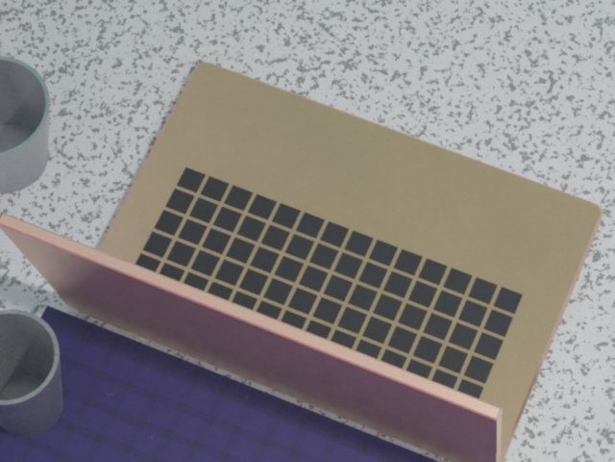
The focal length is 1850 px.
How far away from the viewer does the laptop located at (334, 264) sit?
~131.8 cm
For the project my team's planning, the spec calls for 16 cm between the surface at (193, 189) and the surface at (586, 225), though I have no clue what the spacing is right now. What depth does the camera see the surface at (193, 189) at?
~134.6 cm
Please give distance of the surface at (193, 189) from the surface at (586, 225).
~28.5 cm
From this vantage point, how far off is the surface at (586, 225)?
~132.7 cm
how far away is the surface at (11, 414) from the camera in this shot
~121.8 cm
